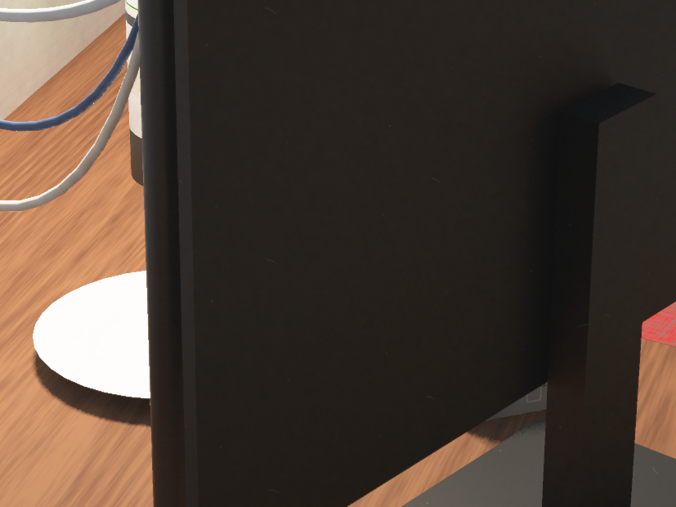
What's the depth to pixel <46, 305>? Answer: 1.72 m, roughly.
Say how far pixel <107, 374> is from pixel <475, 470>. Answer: They're about 0.27 m apart.
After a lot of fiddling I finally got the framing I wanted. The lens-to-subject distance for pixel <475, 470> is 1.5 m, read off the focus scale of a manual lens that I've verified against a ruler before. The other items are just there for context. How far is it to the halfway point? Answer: That comes to 0.75 m.
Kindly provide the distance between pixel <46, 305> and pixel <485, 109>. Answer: Straight line: 0.55 m.
